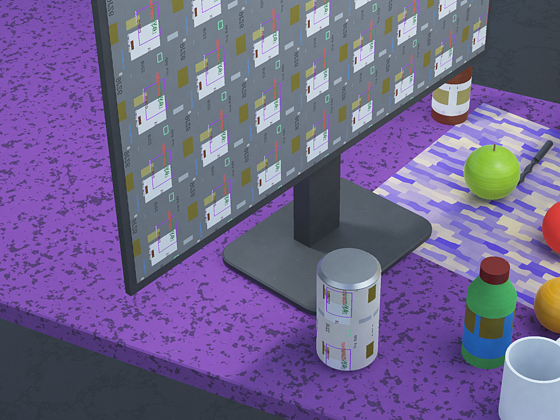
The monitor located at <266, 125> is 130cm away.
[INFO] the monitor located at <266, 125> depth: 130cm
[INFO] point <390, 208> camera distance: 154cm
